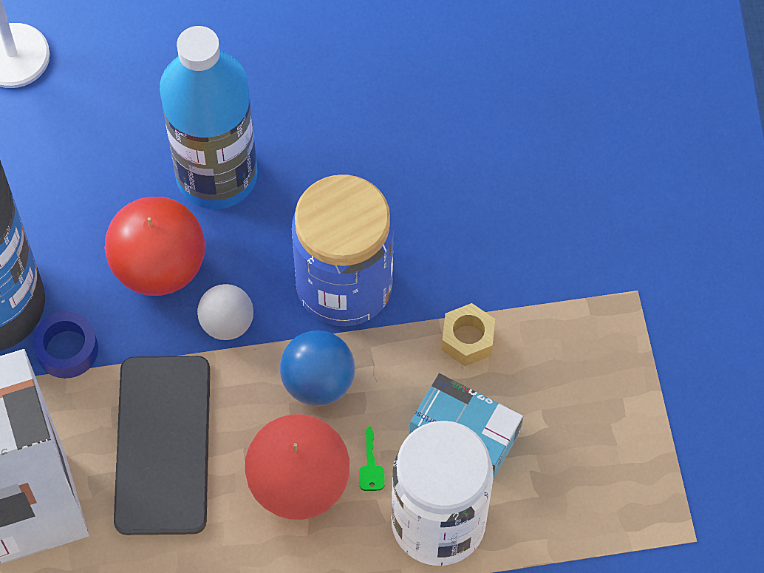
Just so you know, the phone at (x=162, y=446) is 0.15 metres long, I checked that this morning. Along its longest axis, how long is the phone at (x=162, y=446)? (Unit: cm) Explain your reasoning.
True size ≈ 15.0 cm (from the question)
Answer: 15.0 cm
